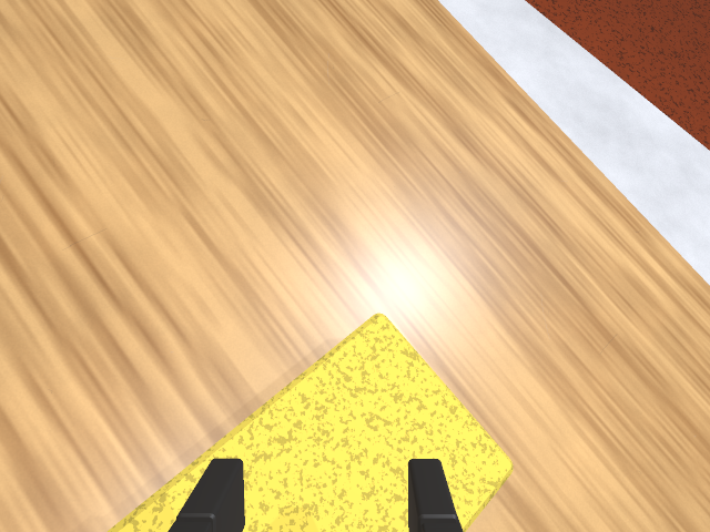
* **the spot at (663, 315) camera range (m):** 0.276
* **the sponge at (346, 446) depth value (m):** 0.169
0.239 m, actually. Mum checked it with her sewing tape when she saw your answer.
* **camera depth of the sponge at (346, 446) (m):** 0.239
